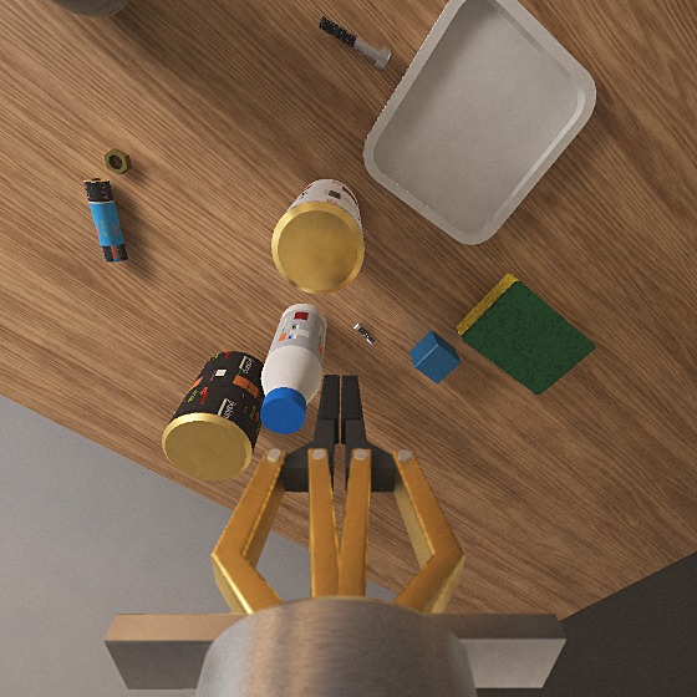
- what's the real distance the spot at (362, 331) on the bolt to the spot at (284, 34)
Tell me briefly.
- 24.1 centimeters or so.
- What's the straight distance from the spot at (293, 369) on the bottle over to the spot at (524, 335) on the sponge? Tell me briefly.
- ~22.2 centimeters
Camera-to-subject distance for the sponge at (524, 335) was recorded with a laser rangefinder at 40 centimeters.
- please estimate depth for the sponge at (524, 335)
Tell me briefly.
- It's 40 centimeters.
